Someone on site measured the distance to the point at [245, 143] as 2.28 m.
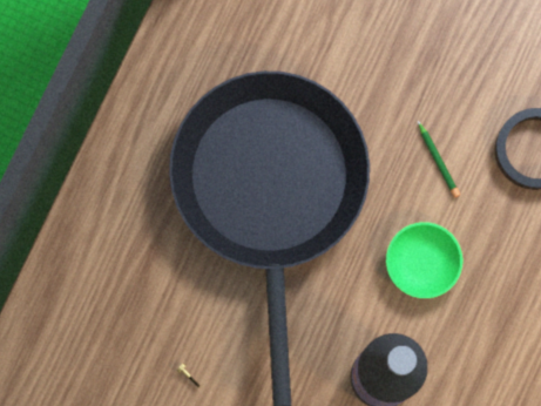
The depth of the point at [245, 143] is 2.28 m.
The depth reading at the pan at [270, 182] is 2.27 m.
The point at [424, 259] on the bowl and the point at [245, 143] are 0.23 m apart.
